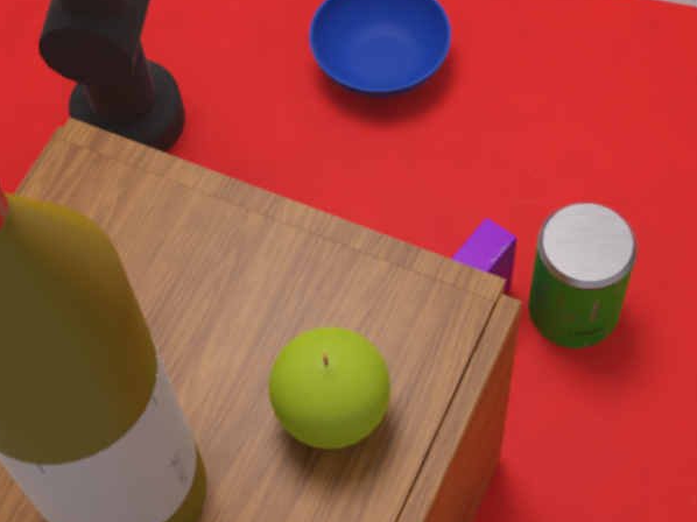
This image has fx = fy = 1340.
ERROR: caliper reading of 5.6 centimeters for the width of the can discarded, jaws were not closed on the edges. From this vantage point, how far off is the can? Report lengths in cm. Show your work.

Physical size ≈ 6.9 cm
Edge pixels: (534, 266), (627, 284)
Apparent size = √((627 − 534)² + (284 − 266)²) = 95 px
Distance = focal length × physical size / apparent size = 1340 × 6.9 / 95 = 97.3 cm
